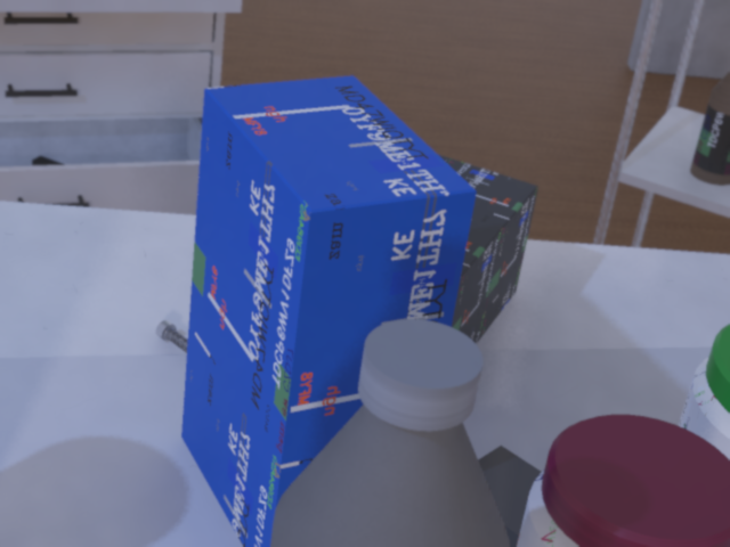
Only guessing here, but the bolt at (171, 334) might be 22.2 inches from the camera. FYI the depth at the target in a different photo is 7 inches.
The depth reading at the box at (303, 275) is 18.2 inches.
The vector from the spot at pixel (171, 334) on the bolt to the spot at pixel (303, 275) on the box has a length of 8.7 inches.
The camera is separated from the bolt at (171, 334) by 26.2 inches.
